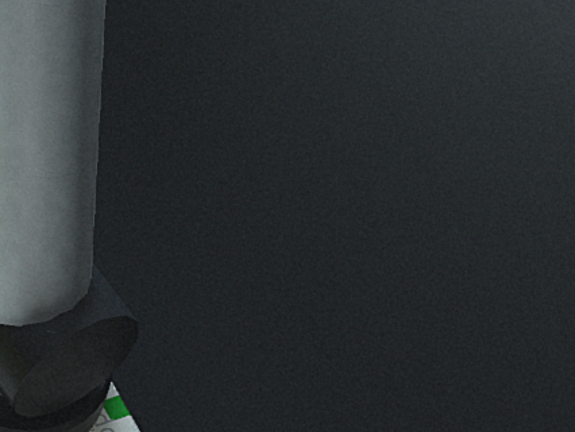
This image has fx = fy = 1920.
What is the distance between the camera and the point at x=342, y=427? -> approx. 1.79 m
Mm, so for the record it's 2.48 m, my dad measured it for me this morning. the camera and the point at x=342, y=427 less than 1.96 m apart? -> no
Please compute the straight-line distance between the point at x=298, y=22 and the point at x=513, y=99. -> approx. 0.4 m
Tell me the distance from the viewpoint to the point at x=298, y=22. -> approx. 2.3 m
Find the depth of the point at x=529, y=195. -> approx. 2.01 m
